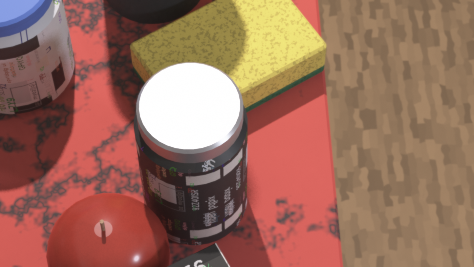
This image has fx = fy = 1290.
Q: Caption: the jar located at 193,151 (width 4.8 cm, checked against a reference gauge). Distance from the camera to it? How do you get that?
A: Actual size = 4.8 cm (given)
Endpoints: (137, 153), (247, 153)
Size in the image = 247 - 137 = 110 px
Distance = focal length * actual size / size in the image = 1290 * 4.8 / 110 = 56.3 cm
